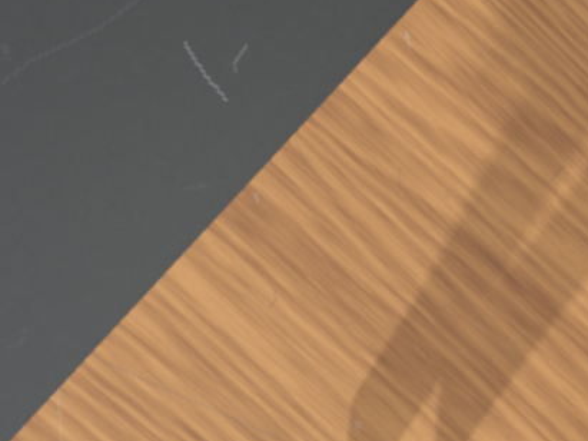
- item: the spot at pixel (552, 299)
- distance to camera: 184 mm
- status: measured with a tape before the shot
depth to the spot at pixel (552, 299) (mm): 184
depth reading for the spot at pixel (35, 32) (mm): 165
